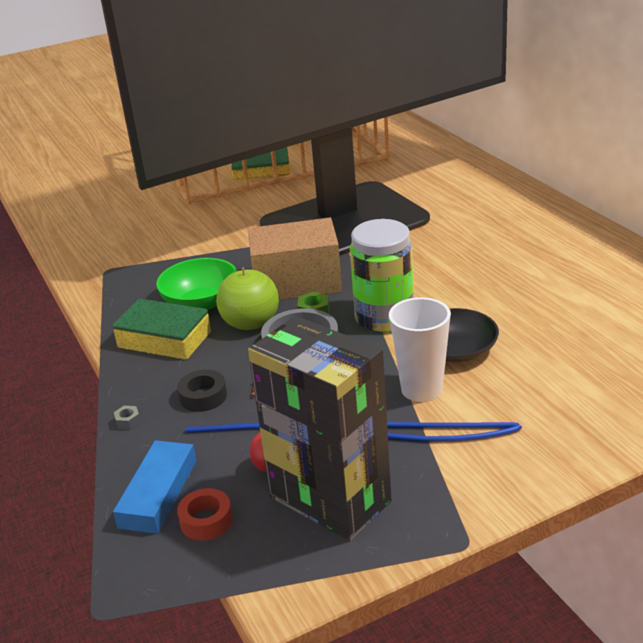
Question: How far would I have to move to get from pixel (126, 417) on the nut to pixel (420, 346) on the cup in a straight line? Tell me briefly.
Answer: 33.5 centimeters

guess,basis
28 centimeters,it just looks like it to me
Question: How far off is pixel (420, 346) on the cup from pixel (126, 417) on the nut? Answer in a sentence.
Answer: That's roughly 33.5 centimeters.

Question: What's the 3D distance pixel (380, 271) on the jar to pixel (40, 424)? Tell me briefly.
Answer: Looks like 159.8 centimeters.

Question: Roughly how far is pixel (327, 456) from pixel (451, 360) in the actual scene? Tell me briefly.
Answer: Straight line: 29.2 centimeters.

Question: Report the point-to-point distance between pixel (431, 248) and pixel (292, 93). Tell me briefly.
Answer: About 28.9 centimeters.

